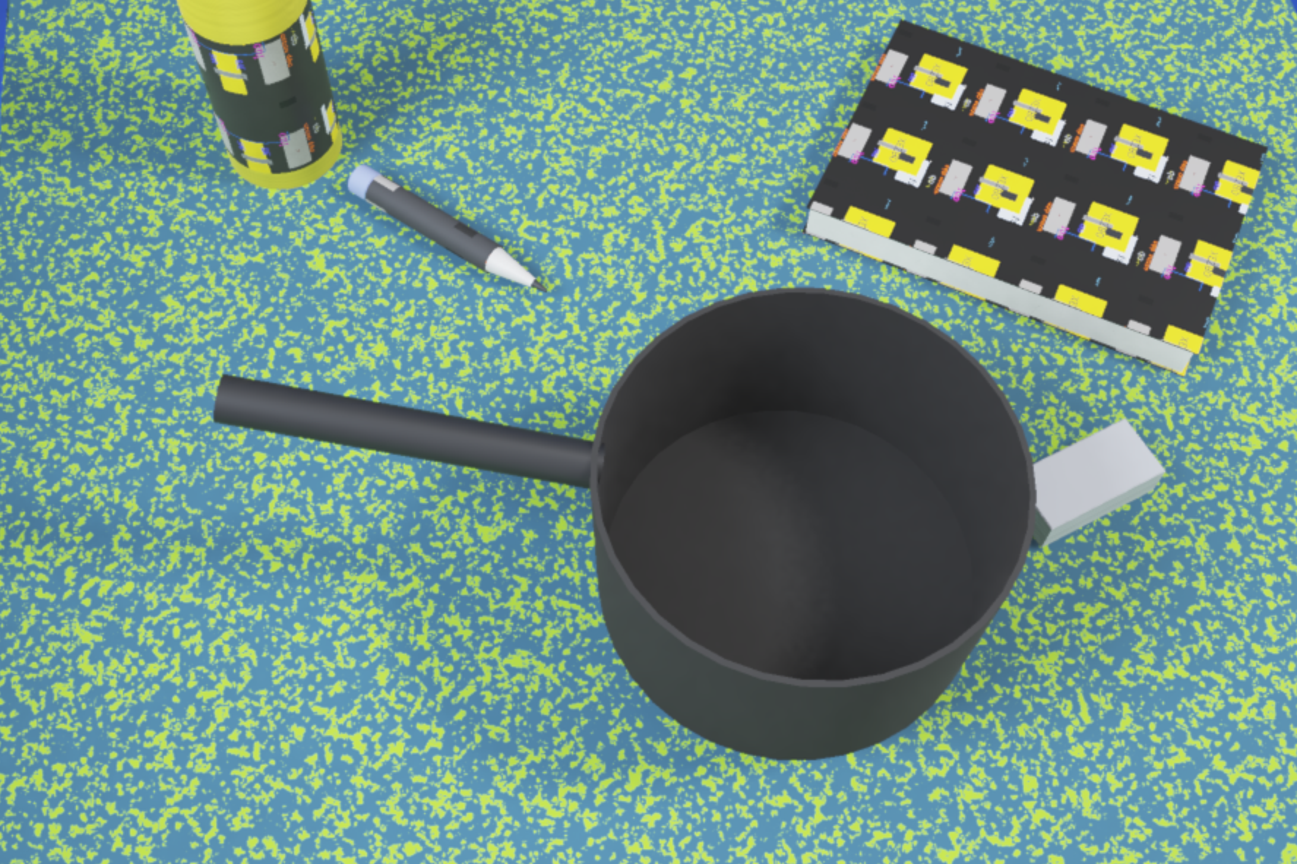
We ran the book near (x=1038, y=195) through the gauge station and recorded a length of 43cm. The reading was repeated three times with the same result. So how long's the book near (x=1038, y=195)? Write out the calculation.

Physical size = 43.0 cm, as given
So the length is 43.0 cm.
